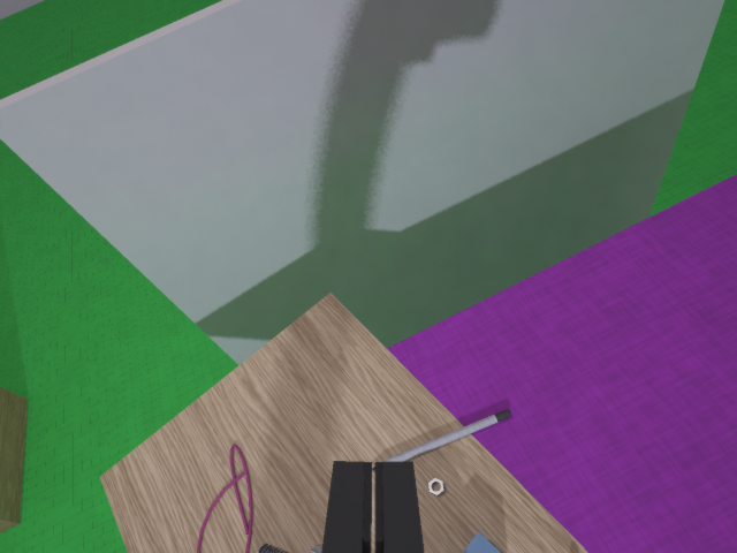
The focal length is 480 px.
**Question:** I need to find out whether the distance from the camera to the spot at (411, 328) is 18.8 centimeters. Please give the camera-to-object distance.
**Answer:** 108.4 centimeters

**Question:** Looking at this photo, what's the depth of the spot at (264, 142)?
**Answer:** 61.1 centimeters

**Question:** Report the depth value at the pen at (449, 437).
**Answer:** 45.5 centimeters

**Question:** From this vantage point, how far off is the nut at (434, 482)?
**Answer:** 43.7 centimeters

